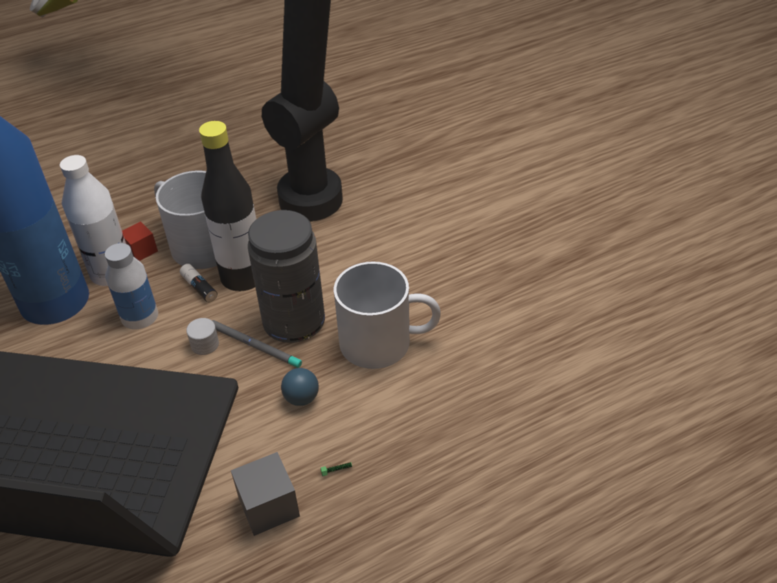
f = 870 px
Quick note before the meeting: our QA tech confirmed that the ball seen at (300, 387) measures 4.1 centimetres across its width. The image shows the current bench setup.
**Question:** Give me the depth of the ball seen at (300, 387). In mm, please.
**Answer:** About 933 millimetres.

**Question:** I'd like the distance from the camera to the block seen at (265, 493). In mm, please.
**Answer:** About 829 millimetres.

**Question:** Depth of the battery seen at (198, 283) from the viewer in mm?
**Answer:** About 1078 millimetres.

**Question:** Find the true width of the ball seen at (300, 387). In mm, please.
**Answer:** 41 millimetres.

